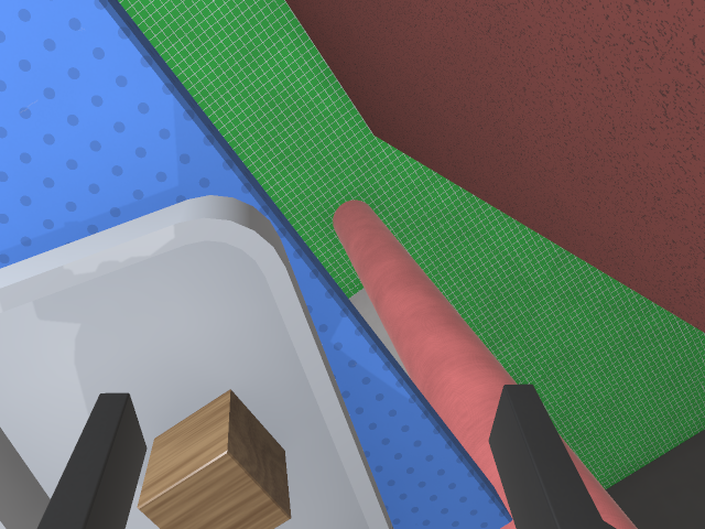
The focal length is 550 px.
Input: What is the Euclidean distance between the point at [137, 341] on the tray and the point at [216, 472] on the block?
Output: 0.059m
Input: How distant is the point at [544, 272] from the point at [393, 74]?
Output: 0.836m
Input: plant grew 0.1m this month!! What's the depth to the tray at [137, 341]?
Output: 0.21m
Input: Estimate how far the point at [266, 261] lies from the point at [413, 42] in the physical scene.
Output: 0.339m
